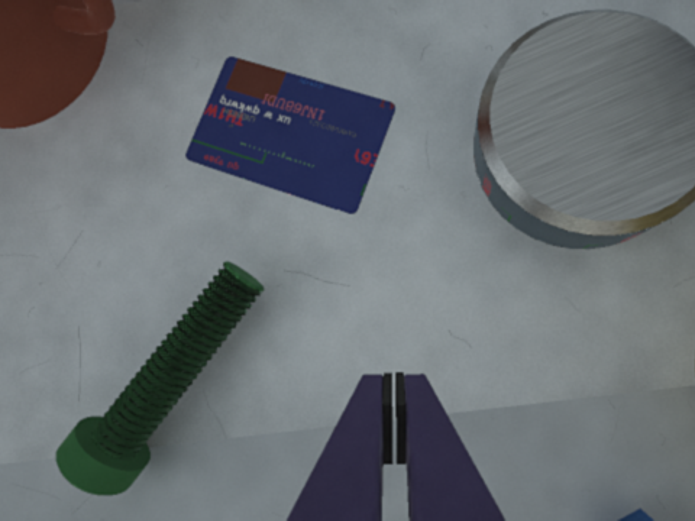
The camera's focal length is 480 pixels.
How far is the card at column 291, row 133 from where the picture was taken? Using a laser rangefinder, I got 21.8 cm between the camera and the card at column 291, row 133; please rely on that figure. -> 21.8 cm
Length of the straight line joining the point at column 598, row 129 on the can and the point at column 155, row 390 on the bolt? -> 18.8 cm
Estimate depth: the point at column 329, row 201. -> 20.9 cm
